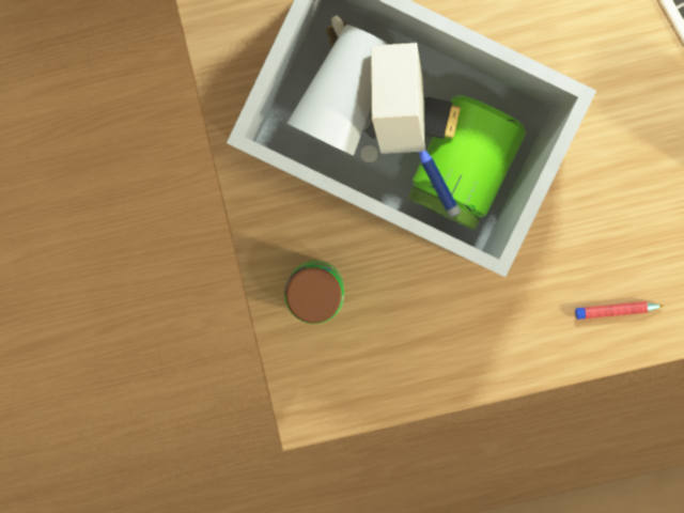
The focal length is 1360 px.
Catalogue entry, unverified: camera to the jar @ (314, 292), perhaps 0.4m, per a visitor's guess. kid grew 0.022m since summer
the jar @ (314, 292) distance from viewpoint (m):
1.4
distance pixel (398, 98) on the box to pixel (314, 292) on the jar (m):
0.2
